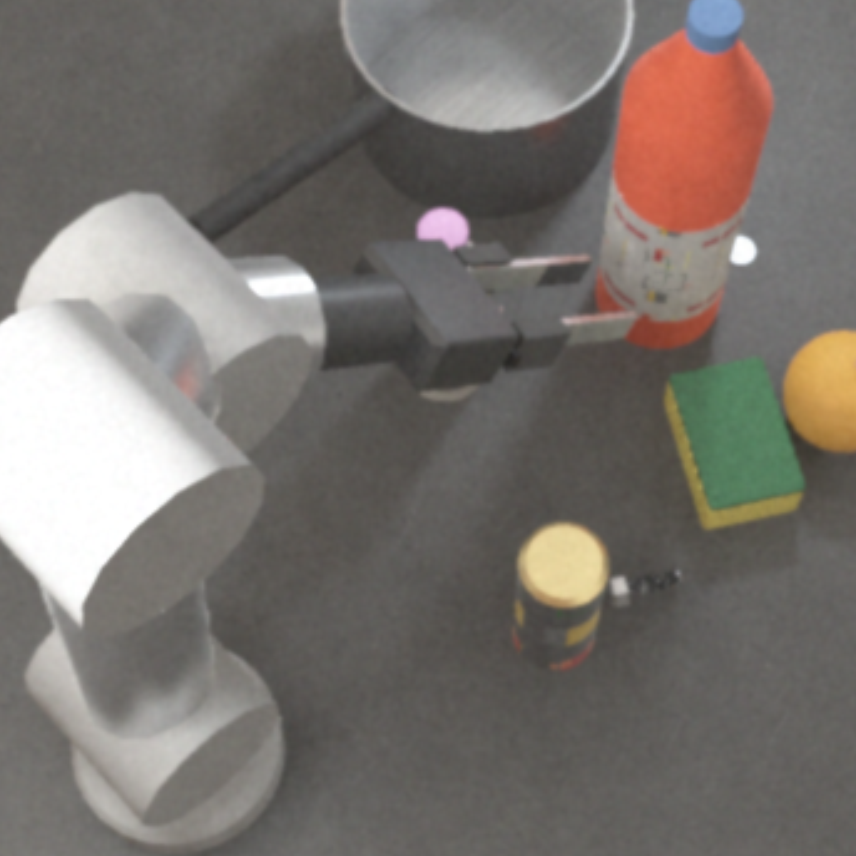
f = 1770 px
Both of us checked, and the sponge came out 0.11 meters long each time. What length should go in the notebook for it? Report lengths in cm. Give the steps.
Real size = 11.0 cm (your figure)
Answer: 11.0 cm
